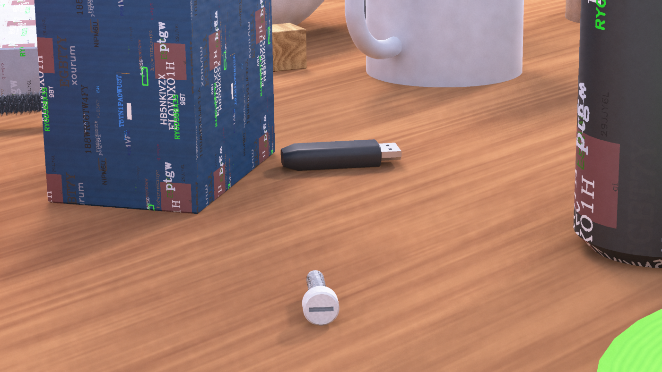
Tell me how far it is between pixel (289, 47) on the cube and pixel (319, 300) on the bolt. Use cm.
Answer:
38.6
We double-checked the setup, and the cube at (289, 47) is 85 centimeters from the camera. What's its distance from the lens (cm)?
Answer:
85
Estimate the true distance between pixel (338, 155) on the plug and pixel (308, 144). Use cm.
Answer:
1.5
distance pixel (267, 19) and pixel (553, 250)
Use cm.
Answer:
18.1
